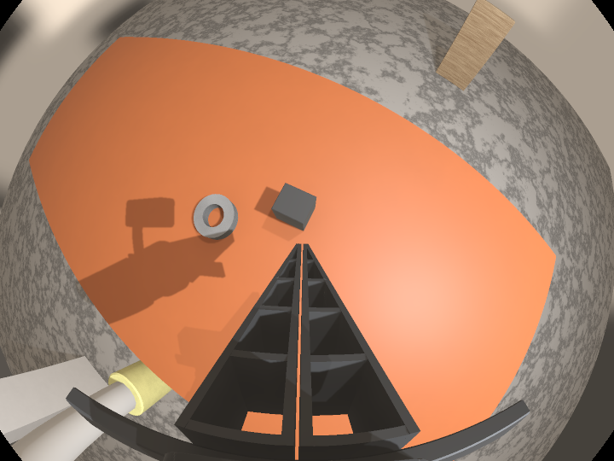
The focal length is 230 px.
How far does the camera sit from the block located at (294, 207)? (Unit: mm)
The camera is 257mm from the block located at (294, 207).
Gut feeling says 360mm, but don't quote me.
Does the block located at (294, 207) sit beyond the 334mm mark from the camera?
no
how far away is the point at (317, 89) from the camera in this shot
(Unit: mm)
Looks like 346mm.
